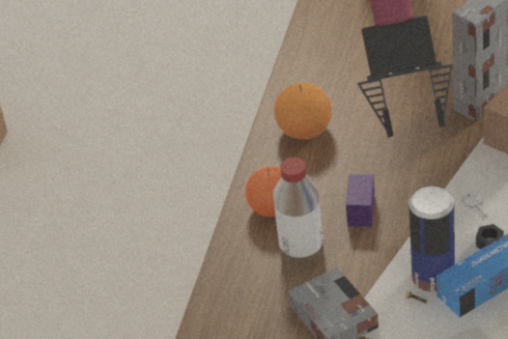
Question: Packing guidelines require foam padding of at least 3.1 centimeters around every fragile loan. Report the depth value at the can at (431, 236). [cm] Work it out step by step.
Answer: Physical size ≈ 5.1 cm
Edge pixels: (411, 240), (454, 238)
Size in pixels = sqrt((454 - 411)^2 + (240 - 238)^2) = 43 px
Focal length ≈ 1660 px
Distance from the camera = focal length * physical size / size in pixels = 1660 * 5.1 / 43 = 196.9 cm
